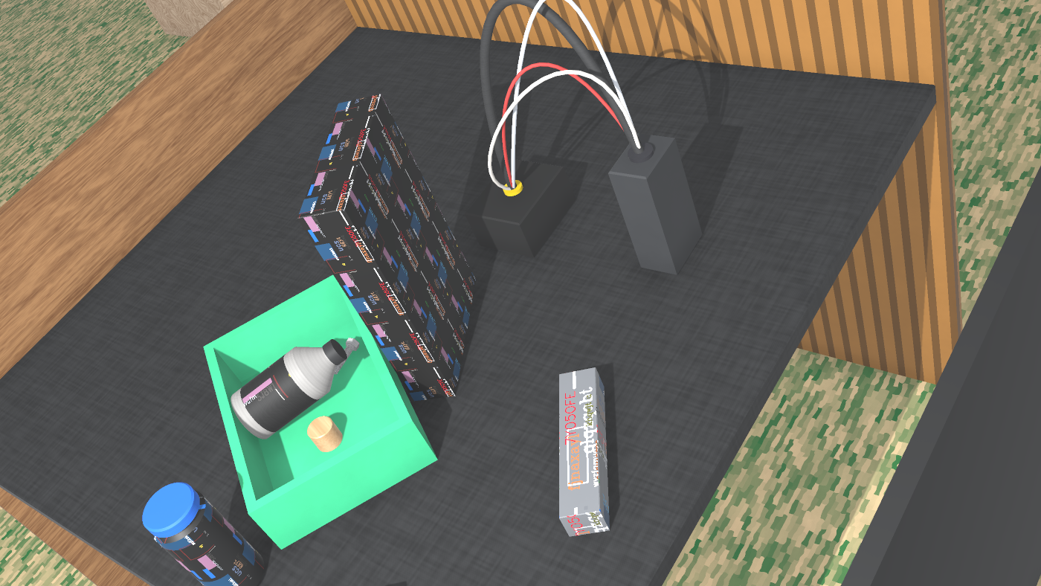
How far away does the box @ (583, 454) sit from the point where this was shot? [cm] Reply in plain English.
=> About 108.8 cm.
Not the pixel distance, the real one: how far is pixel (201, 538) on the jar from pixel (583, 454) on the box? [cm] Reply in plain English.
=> That's roughly 39.8 cm.
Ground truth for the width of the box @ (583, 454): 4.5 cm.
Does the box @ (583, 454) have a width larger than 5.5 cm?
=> No
